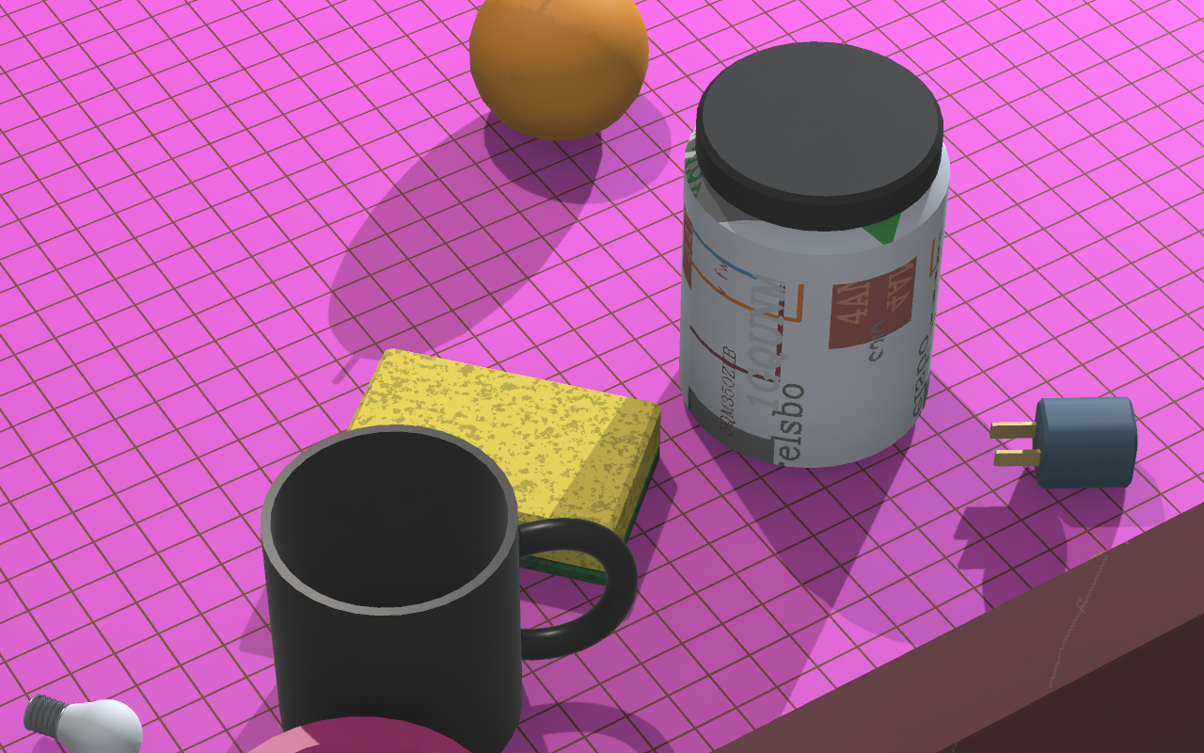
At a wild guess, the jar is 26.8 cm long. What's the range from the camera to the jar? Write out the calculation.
Real span ≈ 14.2 cm
Endpoints: (808, 467), (820, 42)
Apparent span = √((820 - 808)² + (467 - 42)²) = 425 px
Focal length ≈ 3340 px
Depth = focal length × real span / apparent span = 3340 × 14.2 / 425 = 111.6 cm
